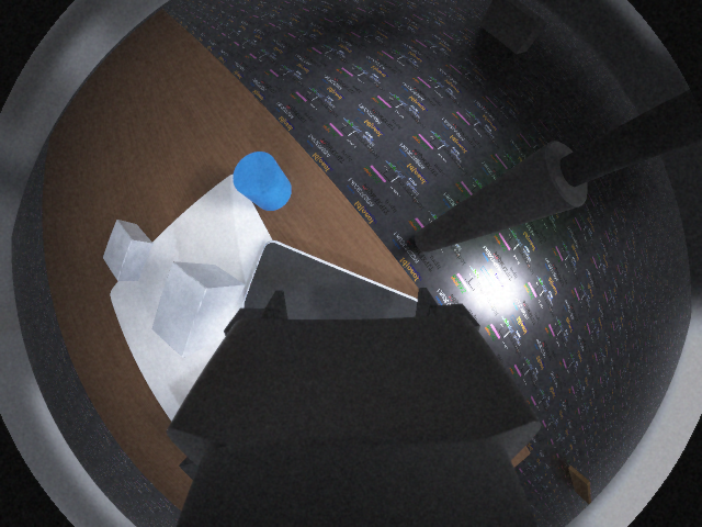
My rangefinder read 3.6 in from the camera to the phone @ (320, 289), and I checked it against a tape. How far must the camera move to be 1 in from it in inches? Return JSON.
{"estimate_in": 2.6}
